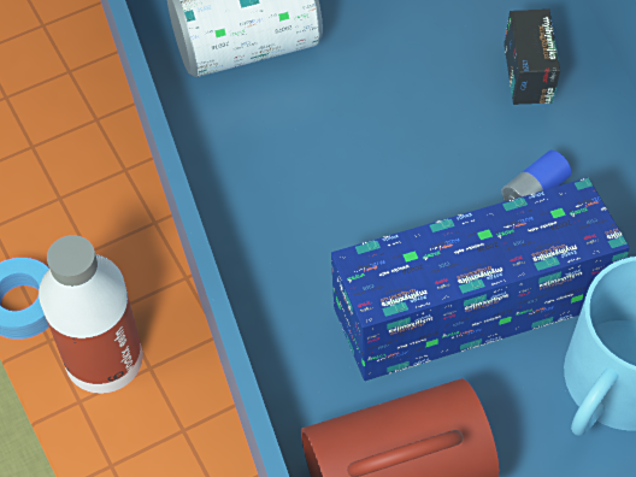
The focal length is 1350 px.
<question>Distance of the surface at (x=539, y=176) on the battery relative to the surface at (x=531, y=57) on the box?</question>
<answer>Around 10.2 centimeters</answer>
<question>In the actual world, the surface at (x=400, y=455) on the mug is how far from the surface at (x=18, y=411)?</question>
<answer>Around 97.4 centimeters</answer>
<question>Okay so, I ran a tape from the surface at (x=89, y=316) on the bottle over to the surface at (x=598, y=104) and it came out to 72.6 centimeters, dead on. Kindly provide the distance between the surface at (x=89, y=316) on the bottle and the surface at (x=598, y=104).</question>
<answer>72.6 centimeters</answer>
